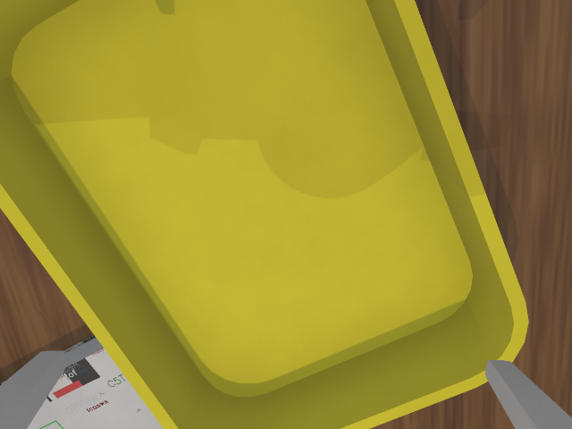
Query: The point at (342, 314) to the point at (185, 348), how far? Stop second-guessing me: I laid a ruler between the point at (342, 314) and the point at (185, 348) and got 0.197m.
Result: 0.197m
